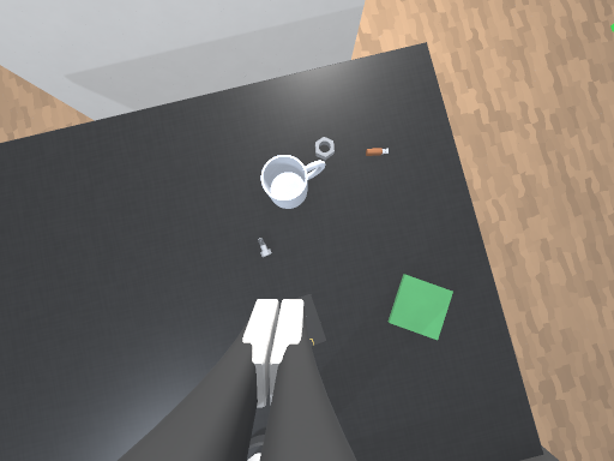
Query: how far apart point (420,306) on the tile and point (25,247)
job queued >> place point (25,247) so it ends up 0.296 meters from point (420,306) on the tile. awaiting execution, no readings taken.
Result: Somewhere around 0.705 meters.
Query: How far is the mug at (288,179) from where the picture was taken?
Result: Depth: 0.469 meters.
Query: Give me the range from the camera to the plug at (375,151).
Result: The plug at (375,151) sits about 0.463 meters away.
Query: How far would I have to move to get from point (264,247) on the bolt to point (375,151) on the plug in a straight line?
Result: About 0.259 meters, straight-line.
